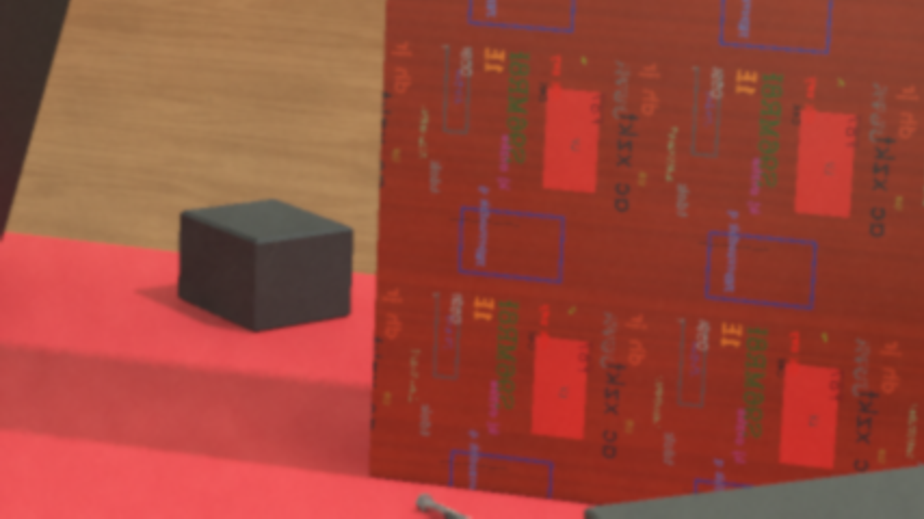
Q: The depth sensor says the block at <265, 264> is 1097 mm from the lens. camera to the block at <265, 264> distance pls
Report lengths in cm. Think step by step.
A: Distance = 109.7 cm (as stated)
No estimate is needed, so the answer is 109.7 cm.
